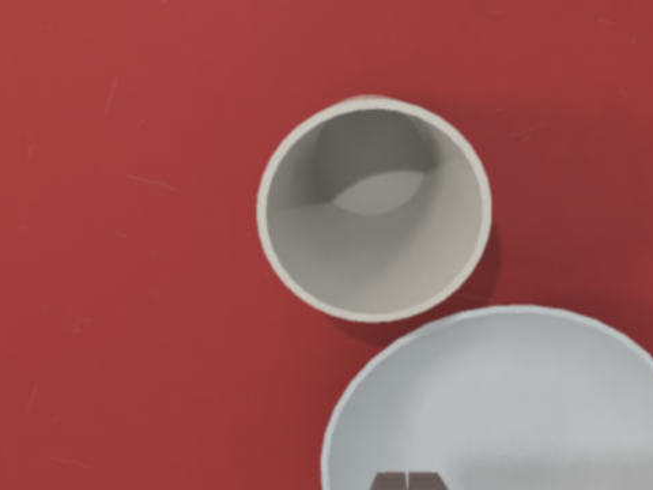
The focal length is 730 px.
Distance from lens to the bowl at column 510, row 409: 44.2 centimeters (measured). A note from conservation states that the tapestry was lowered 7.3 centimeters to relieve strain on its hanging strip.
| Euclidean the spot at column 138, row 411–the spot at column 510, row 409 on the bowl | 22.9 centimeters |
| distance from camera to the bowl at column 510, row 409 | 44.2 centimeters |
